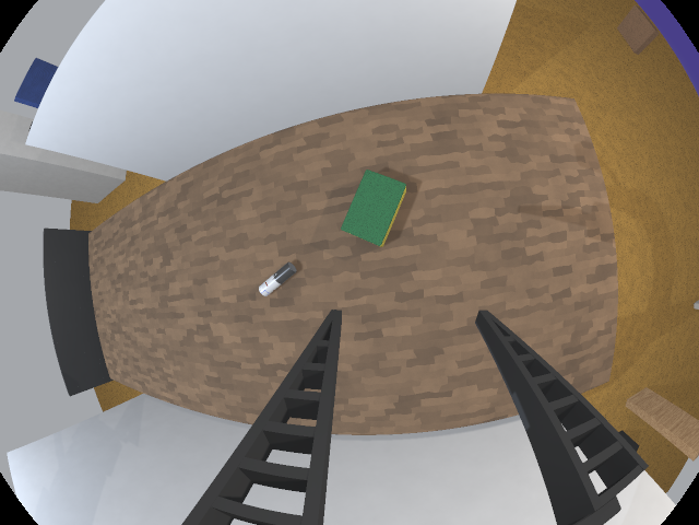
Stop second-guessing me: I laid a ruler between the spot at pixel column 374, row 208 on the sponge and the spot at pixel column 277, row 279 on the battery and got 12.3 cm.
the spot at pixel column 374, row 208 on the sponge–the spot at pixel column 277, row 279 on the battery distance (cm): 12.3
